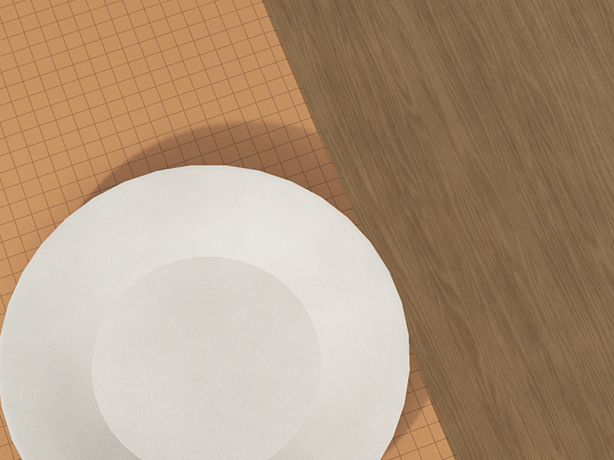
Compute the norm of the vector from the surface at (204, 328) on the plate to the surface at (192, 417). 4.6 cm
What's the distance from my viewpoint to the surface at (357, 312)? 80.9 cm
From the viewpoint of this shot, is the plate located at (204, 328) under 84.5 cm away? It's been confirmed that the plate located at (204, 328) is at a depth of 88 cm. No
